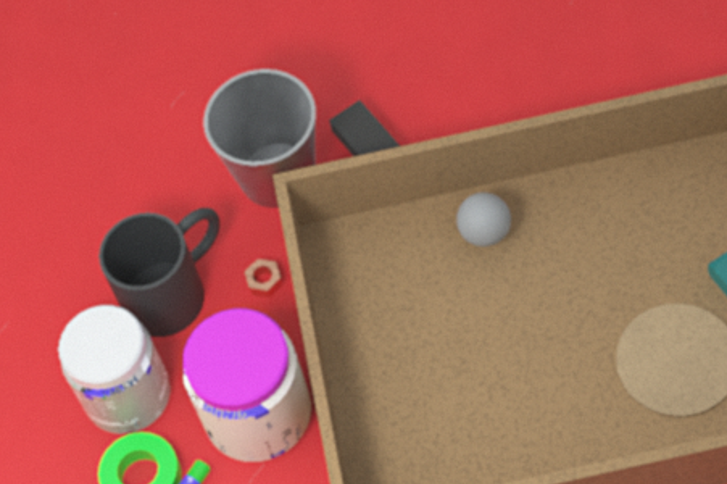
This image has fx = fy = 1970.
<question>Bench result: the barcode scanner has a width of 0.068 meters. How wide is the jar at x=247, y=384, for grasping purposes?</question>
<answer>0.08 meters</answer>
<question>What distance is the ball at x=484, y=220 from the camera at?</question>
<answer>1.54 meters</answer>
